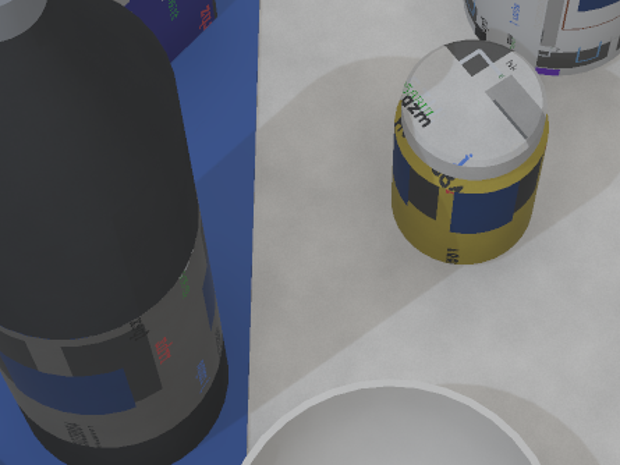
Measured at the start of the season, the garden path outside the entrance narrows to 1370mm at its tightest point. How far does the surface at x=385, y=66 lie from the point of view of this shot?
Approximately 808mm
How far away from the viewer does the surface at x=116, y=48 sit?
Approximately 510mm
